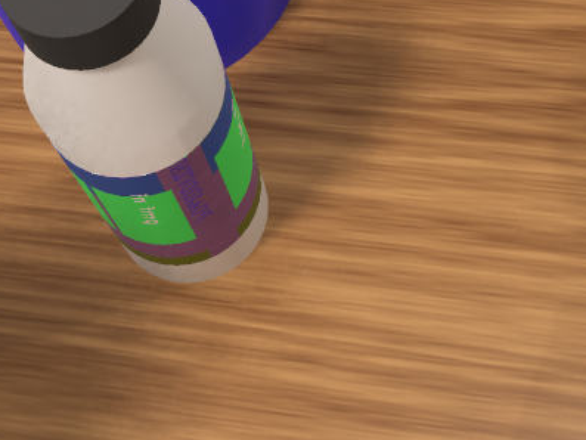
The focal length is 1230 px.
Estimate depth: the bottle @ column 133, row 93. That's 250 mm.
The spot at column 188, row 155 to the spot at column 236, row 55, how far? Approximately 96 mm.
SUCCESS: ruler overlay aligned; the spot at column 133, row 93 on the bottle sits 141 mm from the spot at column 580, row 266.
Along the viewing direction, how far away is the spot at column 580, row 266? It's 330 mm away.
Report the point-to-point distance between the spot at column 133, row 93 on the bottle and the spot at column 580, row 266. 141 mm
